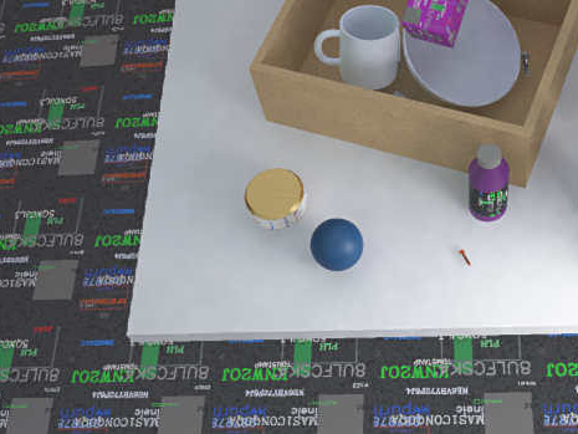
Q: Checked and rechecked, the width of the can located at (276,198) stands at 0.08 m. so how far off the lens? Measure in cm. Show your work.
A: Actual size ≈ 8.0 cm (as stated)
Endpoints: (248, 207), (303, 189)
Size in pixels = sqrt((303 - 248)^2 + (207 - 189)^2) = 58 px
Focal length ≈ 900 px
Distance = focal length * actual size / size in pixels = 900 * 8.0 / 58 = 124.1 cm
